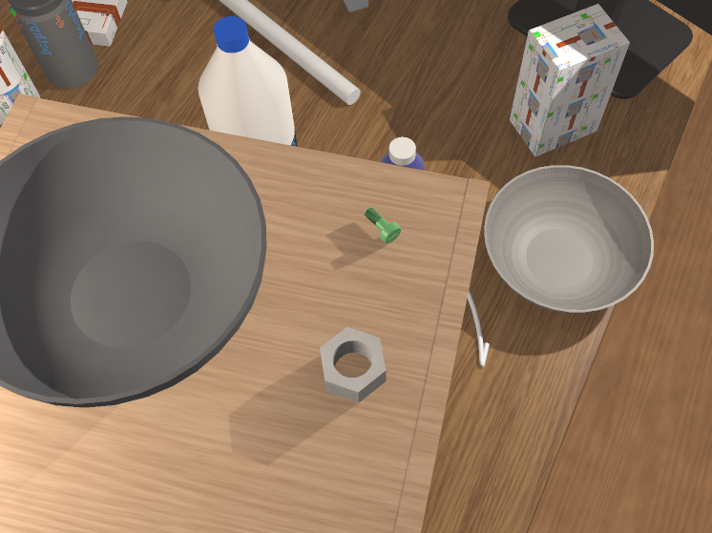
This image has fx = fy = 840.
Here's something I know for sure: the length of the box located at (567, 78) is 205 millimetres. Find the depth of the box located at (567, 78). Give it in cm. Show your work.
Real size ≈ 20.5 cm, as given
Endpoints: (535, 155), (590, 6)
Size in pixels = √((590 − 535)² + (155 − 6)²) = 159 px
Depth = focal length × real size ÷ size in pixels = 840 × 20.5 ÷ 159 = 108.3 cm
